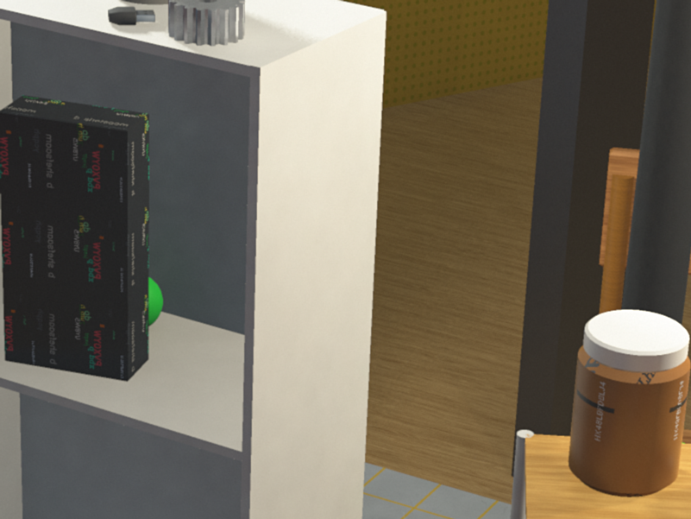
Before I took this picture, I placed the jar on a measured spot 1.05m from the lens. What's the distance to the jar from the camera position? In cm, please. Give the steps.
Depth = 105.0 cm (as stated)
So the depth is 105.0 cm.
